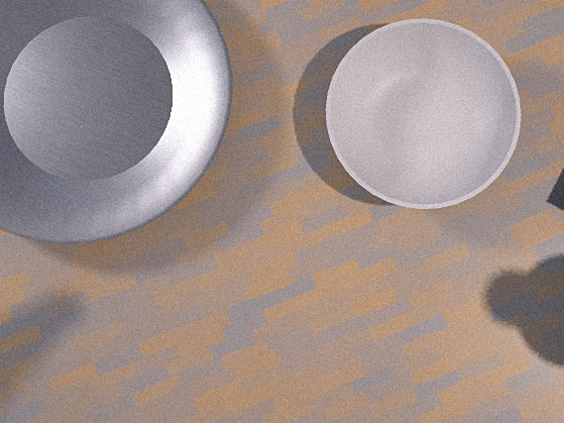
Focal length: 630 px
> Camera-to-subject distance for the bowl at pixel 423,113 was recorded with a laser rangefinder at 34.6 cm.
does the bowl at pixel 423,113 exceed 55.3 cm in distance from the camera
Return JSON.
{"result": false}
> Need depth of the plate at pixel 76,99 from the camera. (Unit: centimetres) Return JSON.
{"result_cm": 36.2}
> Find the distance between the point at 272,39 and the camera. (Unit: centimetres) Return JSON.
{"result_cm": 36.1}
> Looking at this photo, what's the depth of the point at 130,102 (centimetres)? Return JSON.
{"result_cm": 36}
